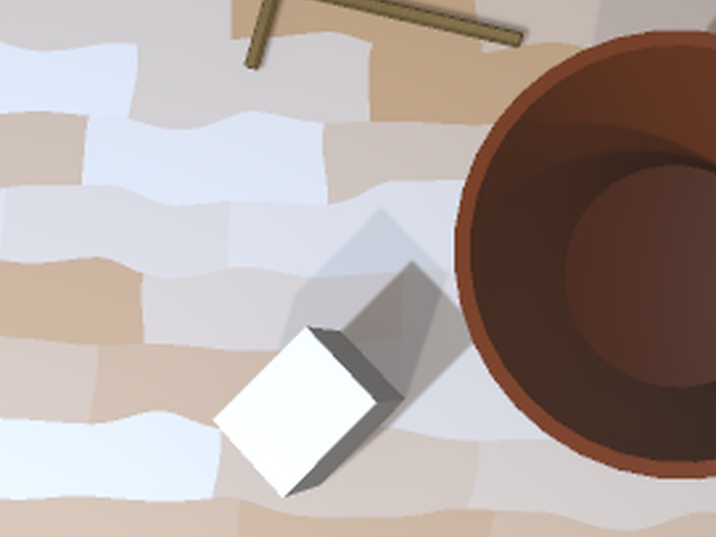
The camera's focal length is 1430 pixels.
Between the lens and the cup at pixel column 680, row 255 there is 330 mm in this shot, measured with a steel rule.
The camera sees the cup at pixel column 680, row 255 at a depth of 330 mm.
